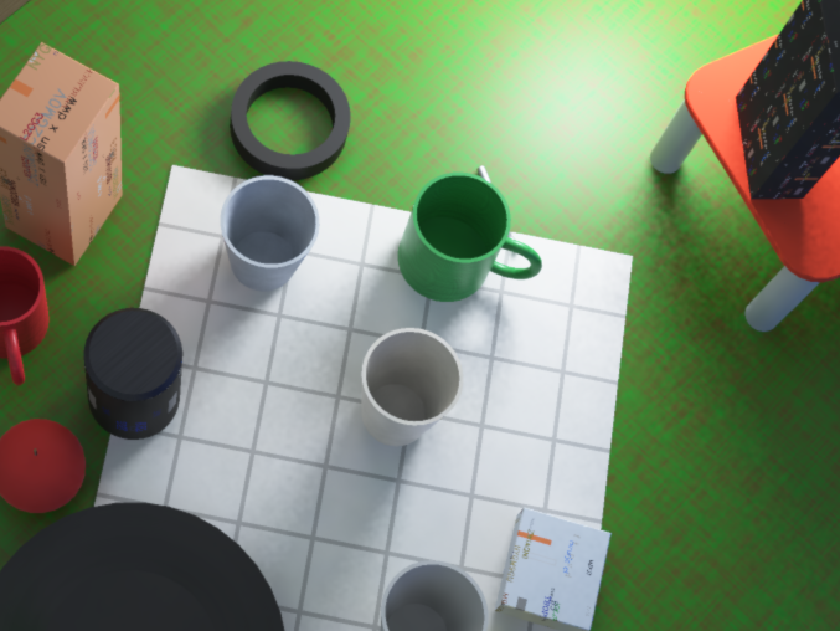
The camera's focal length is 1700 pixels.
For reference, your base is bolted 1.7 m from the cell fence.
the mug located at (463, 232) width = 0.09 m
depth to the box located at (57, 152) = 1.23 m
